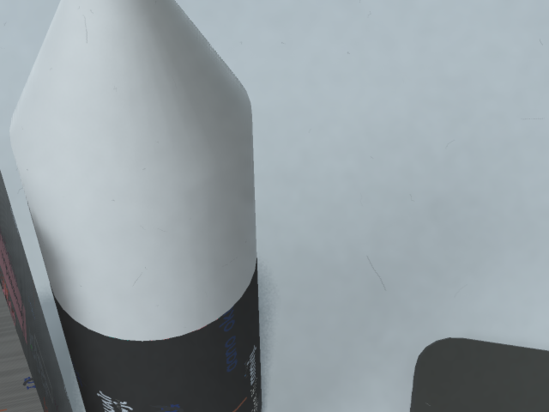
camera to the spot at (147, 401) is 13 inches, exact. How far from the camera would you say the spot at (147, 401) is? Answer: 13 inches
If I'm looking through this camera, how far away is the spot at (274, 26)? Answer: ~25.4 inches
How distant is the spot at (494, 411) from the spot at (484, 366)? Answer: ~1 inch
